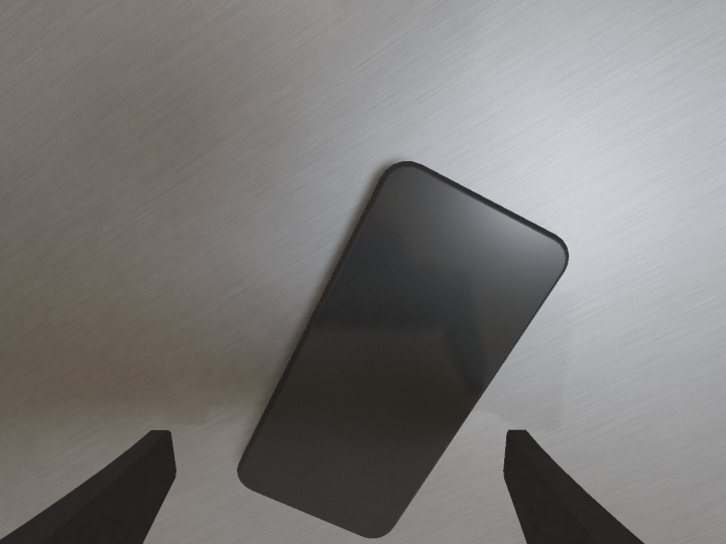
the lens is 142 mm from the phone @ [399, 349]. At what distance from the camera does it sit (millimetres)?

Depth: 142 millimeters.

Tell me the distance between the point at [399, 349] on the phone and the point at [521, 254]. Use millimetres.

I get 52 millimeters.

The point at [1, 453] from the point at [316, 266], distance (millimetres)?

I get 158 millimeters.

